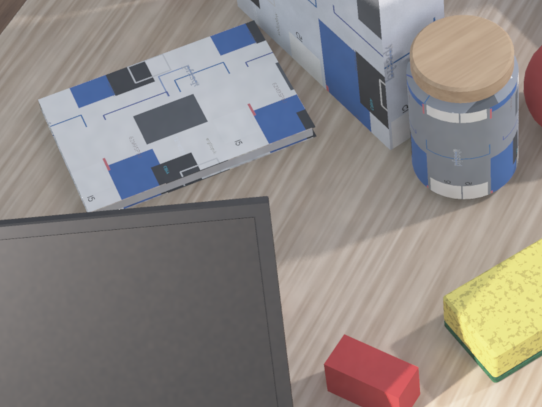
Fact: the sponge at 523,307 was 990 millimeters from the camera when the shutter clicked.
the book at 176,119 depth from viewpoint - 1119 millimeters
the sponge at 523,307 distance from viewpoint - 990 millimeters
